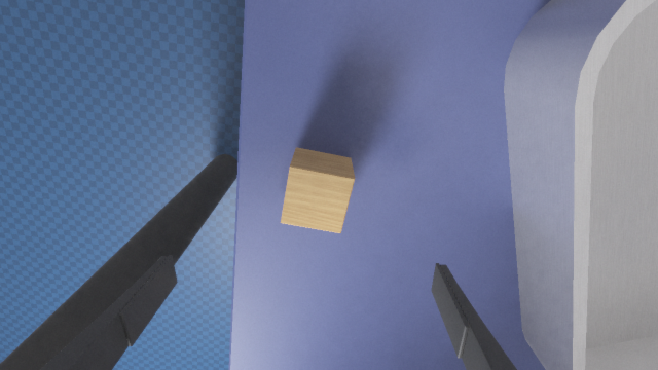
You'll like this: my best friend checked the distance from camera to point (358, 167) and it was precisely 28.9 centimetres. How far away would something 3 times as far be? It works out to 86.7 centimetres.
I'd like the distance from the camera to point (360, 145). 28.1 centimetres from the camera.
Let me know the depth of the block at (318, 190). Depth: 24.4 centimetres.
